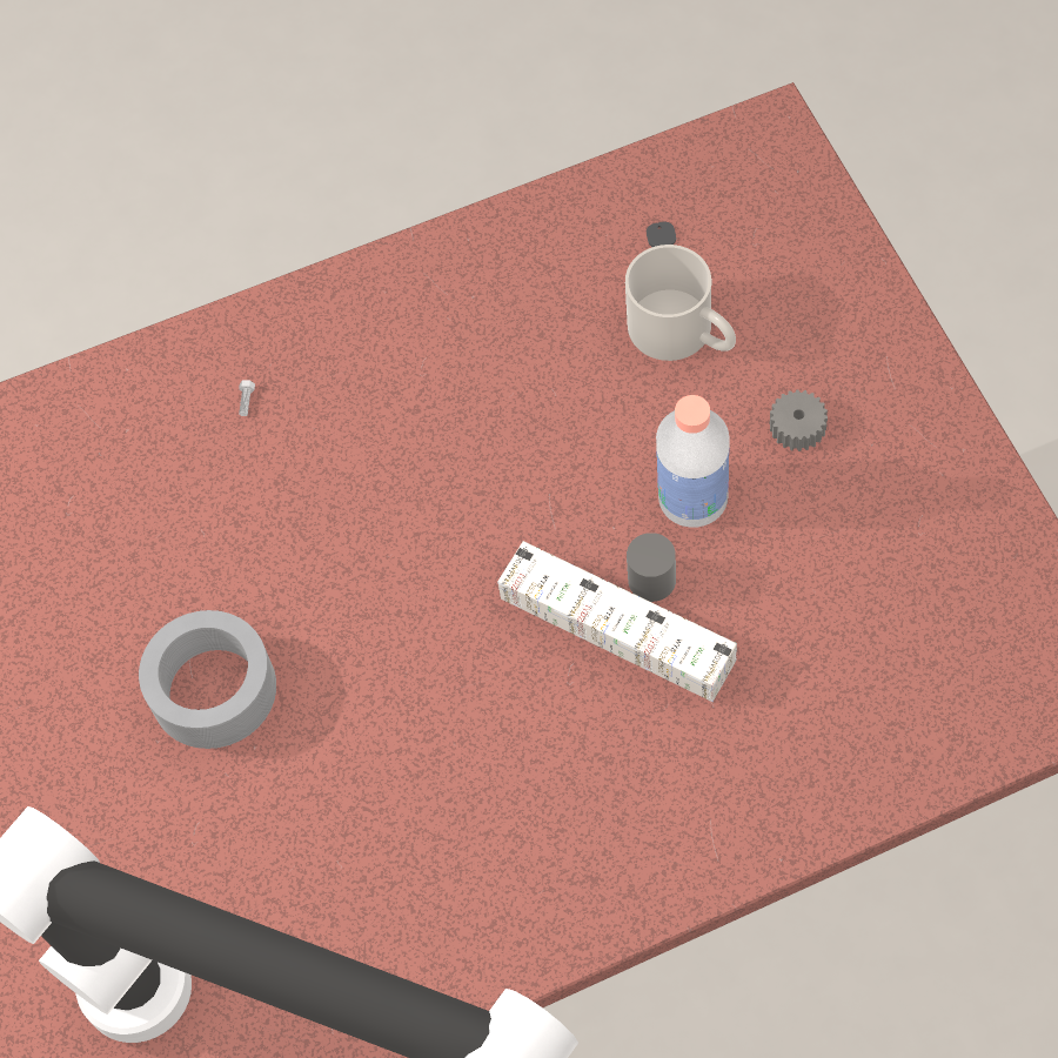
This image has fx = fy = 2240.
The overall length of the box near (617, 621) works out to 22 centimeters.
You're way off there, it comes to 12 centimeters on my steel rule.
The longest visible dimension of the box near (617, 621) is 12 centimeters.
